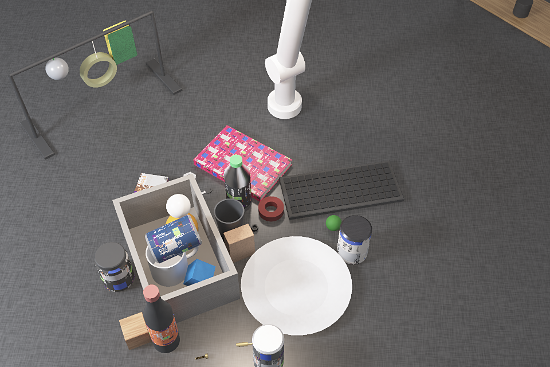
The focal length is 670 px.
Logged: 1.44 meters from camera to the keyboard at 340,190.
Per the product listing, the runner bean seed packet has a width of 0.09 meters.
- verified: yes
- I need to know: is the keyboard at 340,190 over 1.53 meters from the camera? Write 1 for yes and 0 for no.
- 0
